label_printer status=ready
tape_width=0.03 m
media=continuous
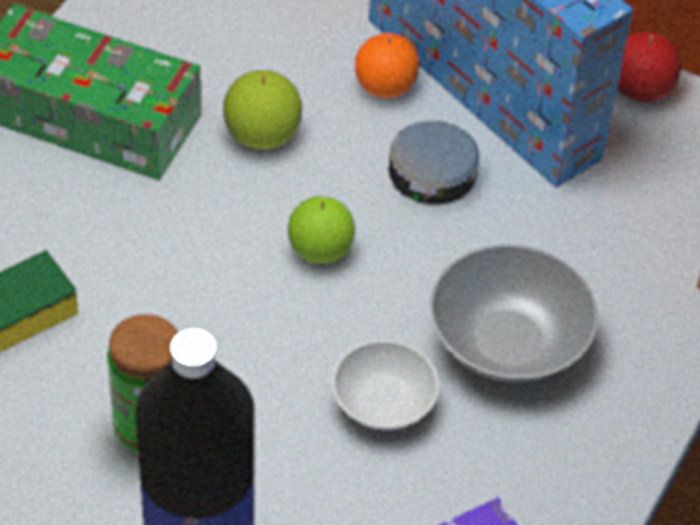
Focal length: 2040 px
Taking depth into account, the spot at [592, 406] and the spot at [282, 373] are 0.27 m apart.
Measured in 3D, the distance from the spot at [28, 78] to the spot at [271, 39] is 0.27 m.
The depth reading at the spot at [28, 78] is 1.91 m.
